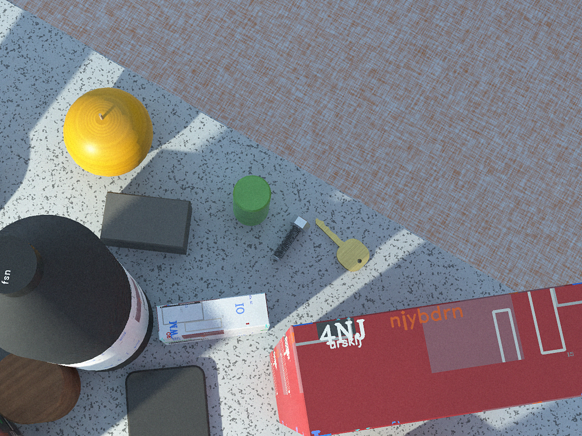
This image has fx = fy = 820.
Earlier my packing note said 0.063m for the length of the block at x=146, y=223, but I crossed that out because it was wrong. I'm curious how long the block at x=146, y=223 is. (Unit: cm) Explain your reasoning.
Distance from the camera ≈ 70.6 cm
Opposite edges: (103, 218), (189, 228)
Span in pixels = √((189 − 103)² + (228 − 218)²) = 87 px
Physical span = distance from the camera × span in pixels / focal length = 70.6 × 87 / 820 = 7.5 cm
